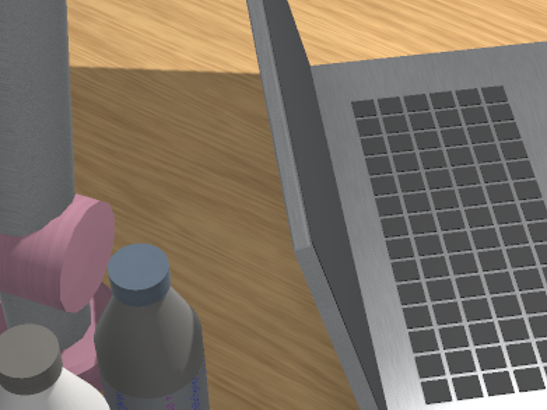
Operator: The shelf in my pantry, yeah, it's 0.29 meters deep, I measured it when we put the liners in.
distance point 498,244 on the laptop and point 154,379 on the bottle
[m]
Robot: It comes to 0.296 meters.
